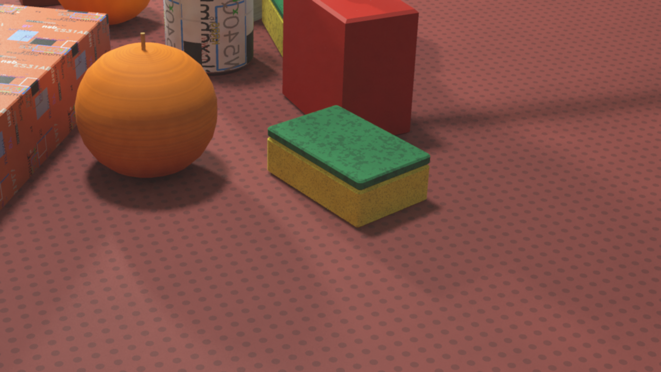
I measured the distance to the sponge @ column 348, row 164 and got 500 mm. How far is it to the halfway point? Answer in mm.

250

